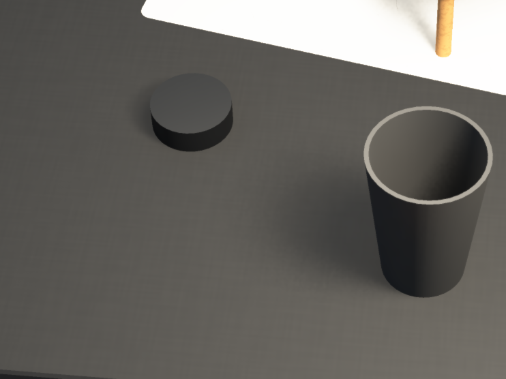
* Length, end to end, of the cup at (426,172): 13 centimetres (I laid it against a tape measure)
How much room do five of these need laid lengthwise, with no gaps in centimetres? 65 cm
